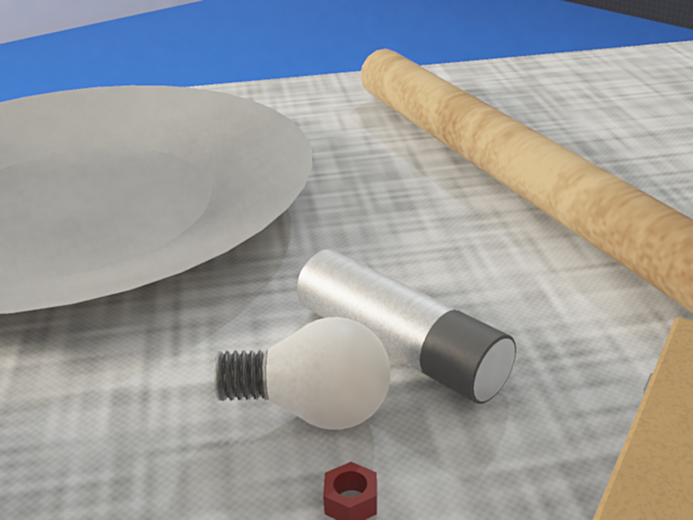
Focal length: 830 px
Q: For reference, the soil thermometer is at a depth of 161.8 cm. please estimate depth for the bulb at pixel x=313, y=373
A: It's about 20.9 cm away.
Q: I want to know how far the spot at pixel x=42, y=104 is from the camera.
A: The depth is 40.3 cm.
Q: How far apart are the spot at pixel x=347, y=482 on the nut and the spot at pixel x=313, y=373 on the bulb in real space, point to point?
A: ~2.8 cm
